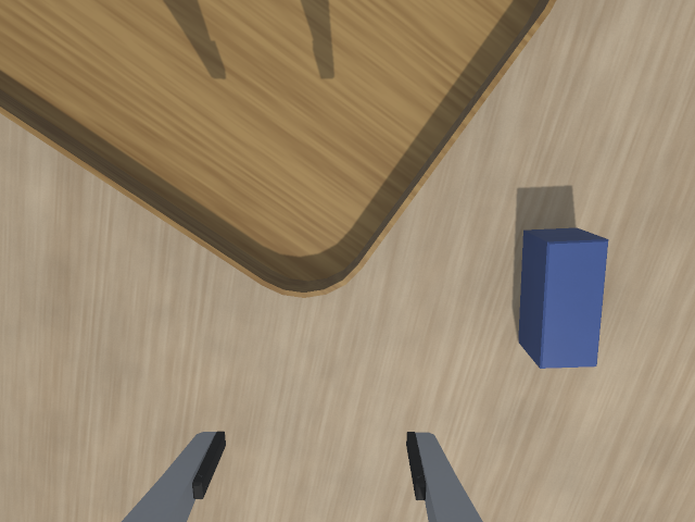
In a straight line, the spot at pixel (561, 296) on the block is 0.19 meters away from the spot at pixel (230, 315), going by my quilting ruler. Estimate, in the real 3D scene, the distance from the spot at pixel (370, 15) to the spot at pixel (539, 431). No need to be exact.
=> It comes to 0.27 meters.
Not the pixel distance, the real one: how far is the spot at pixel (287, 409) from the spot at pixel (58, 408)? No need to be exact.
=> I get 0.15 meters.
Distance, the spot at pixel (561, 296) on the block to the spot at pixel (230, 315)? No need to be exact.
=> It comes to 0.19 meters.
